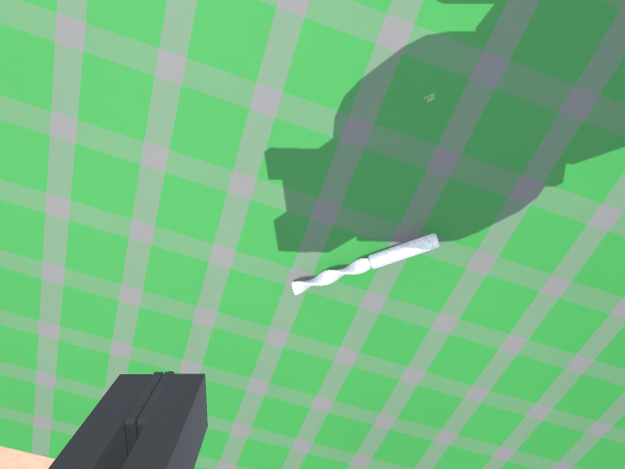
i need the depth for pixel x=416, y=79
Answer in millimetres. approximately 142 millimeters
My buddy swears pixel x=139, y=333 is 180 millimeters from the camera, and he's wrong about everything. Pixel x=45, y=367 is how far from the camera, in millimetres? approximately 208 millimeters
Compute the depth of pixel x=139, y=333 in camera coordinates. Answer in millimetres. approximately 196 millimeters
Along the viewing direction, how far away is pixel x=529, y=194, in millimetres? approximately 158 millimeters
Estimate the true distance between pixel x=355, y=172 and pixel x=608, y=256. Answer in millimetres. approximately 99 millimeters
